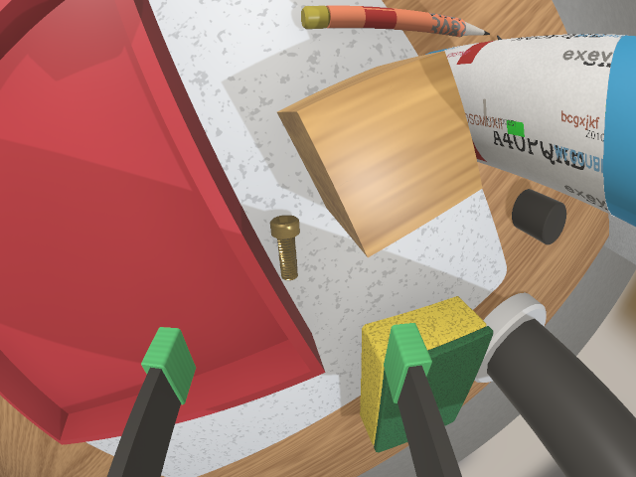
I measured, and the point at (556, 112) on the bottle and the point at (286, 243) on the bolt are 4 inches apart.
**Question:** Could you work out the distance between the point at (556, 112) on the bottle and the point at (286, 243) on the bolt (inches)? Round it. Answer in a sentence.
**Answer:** The 3D distance between the point at (556, 112) on the bottle and the point at (286, 243) on the bolt comes to 4 inches.

